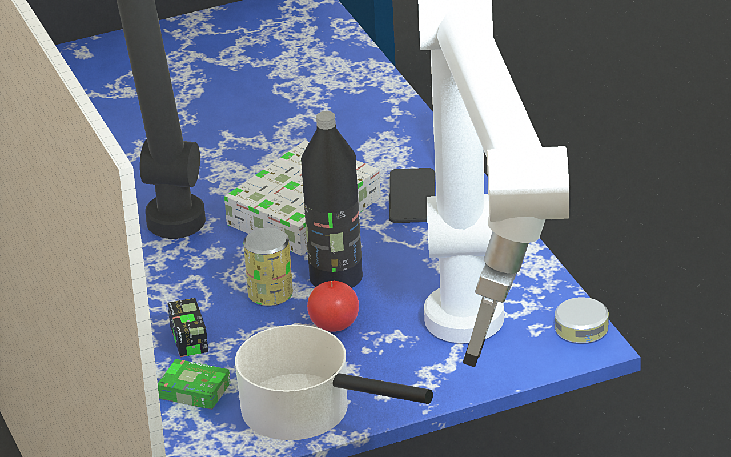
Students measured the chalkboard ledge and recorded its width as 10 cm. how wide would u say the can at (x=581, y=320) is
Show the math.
Distance from the camera ≈ 431.0 cm
Opposite edges: (554, 320), (607, 320)
Size in the image = 607 - 554 = 53 px
Focal length ≈ 2730 px
Real size = distance from the camera × size in the image / focal length = 431.0 × 53 / 2730 = 8.4 cm
